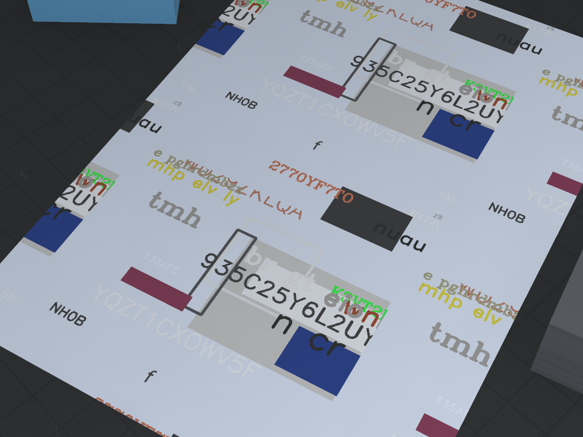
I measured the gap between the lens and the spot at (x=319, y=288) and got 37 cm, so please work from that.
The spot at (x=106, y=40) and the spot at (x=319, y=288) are 16.2 cm apart.
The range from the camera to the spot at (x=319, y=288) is 37 cm.
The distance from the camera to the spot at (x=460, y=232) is 38.5 cm.
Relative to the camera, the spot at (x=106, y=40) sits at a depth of 44.8 cm.
